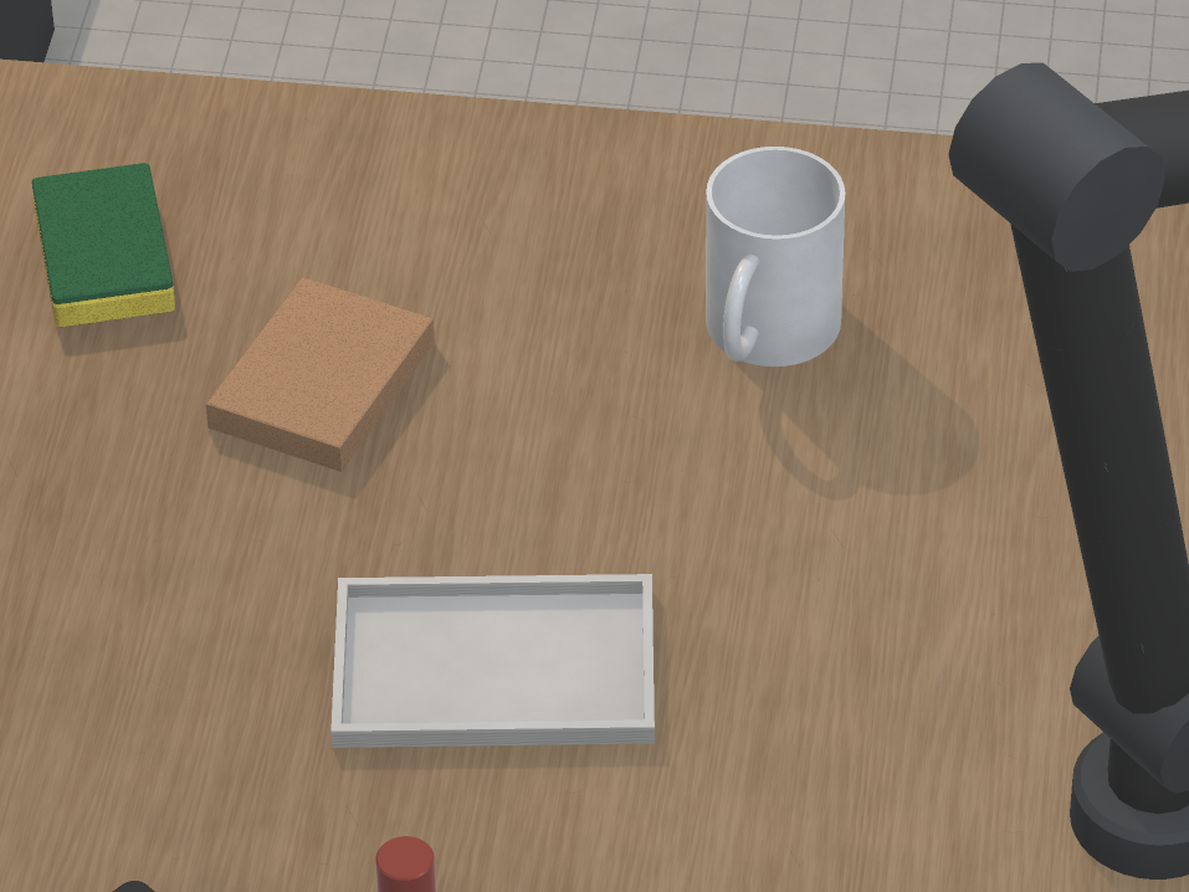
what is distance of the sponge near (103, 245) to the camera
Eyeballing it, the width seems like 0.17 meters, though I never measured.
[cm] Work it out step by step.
Physical size ≈ 6.9 cm
Opposite edges: (44, 254), (163, 234)
Size in pixels = √((163 − 44)² + (254 − 234)²) = 121 px
Focal length ≈ 4910 px
Depth = focal length × physical size / size in pixels = 4910 × 6.9 / 121 = 280.0 cm
